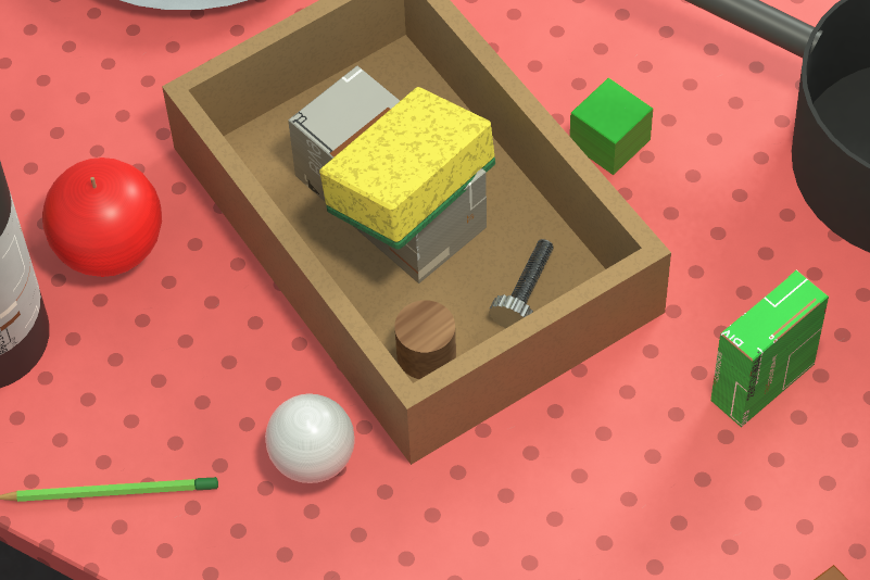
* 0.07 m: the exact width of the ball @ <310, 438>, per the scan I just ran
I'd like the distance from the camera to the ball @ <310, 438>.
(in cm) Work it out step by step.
Real size ≈ 7.0 cm (from the question)
Endpoints: (278, 407), (341, 470)
Apparent size = √((341 - 278)² + (470 - 407)²) = 89 px
Focal length ≈ 2450 px
Depth = focal length × real size / apparent size = 2450 × 7.0 / 89 = 192.7 cm
